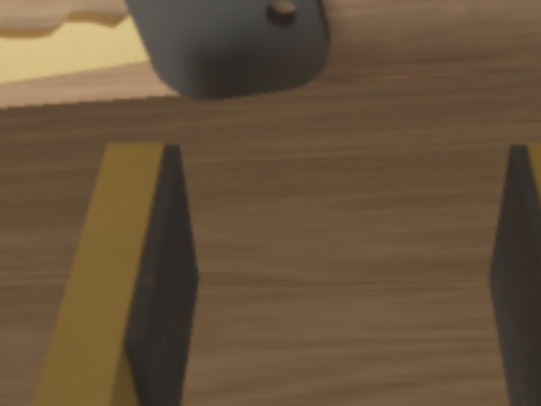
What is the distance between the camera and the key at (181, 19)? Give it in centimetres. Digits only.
11.2

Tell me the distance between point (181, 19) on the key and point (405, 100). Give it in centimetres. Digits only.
56.8

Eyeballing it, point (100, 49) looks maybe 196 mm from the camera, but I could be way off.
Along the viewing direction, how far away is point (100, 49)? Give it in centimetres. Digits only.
11.8

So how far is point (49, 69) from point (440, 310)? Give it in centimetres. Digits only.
43.2

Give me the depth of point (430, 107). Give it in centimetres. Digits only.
65.5

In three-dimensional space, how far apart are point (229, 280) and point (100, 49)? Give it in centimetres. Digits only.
45.9

